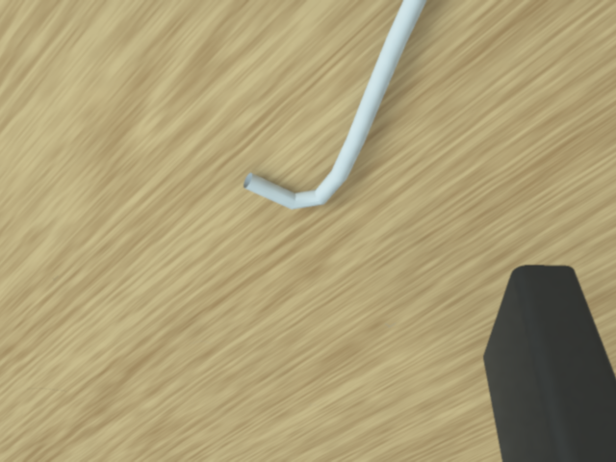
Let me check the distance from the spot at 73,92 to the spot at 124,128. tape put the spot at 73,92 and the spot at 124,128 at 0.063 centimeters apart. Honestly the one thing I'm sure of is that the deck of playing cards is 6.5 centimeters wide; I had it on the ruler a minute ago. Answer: About 1.4 centimeters, going by the photo. Is 0.063 centimeters a typo?
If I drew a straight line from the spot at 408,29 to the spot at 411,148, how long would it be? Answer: roughly 3.7 centimeters
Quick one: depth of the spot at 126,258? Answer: roughly 21.4 centimeters
